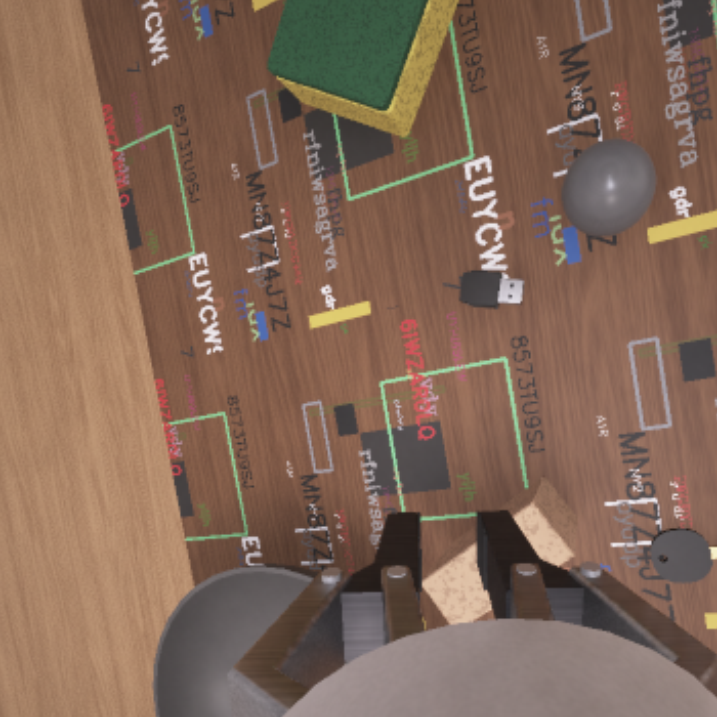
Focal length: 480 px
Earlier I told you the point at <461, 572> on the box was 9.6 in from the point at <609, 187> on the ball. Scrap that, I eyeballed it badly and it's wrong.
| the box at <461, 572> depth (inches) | 7.8 |
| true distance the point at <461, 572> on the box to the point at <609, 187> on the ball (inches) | 6.9 |
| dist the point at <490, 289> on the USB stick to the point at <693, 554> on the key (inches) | 6.5 |
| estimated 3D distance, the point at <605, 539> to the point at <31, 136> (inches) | 72.3 |
